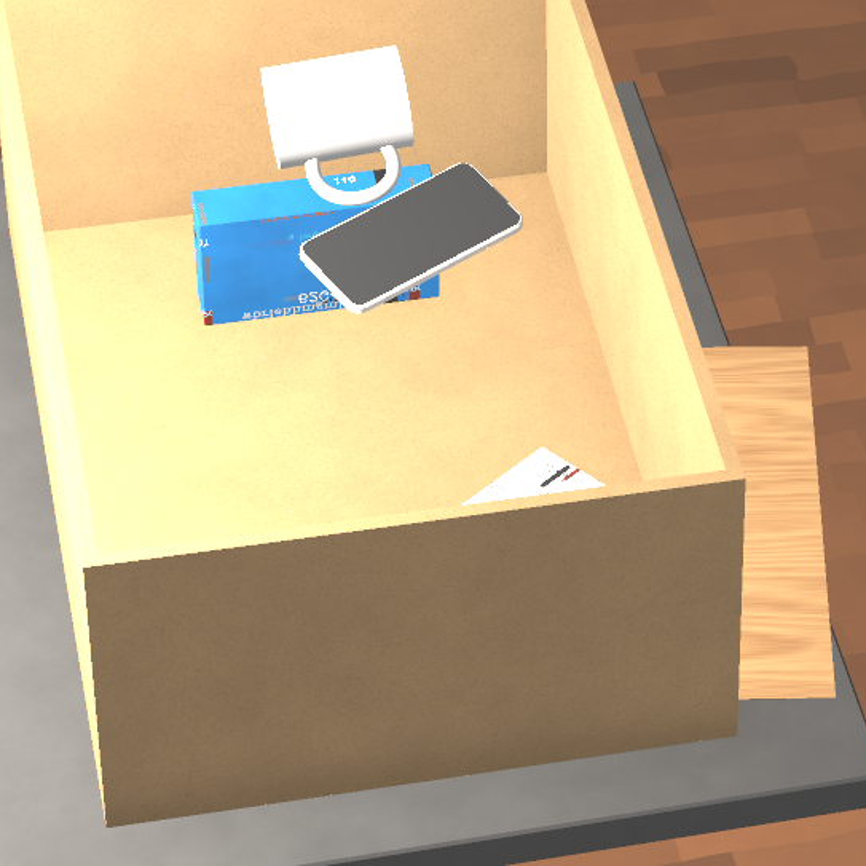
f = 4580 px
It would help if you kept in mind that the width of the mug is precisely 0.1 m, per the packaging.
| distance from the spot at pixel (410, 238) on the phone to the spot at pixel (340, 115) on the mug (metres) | 0.1 |
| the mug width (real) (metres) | 0.1 |
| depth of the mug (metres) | 3.3 |
